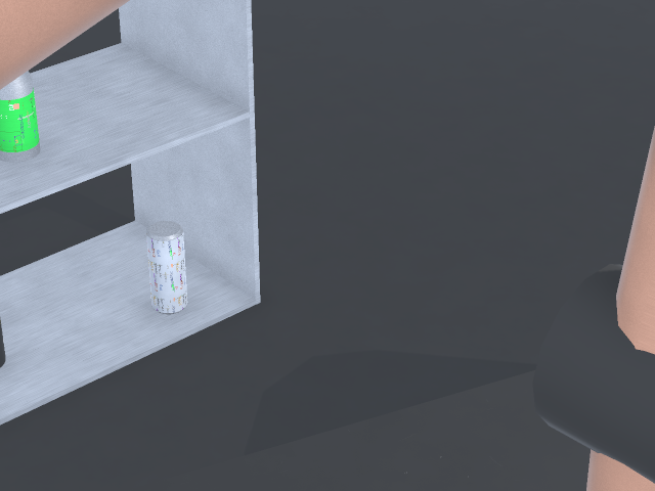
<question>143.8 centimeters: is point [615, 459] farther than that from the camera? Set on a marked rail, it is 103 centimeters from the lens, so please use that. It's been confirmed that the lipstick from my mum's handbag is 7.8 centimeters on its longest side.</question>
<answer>no</answer>
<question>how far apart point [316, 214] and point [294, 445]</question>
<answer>approx. 180.6 centimeters</answer>
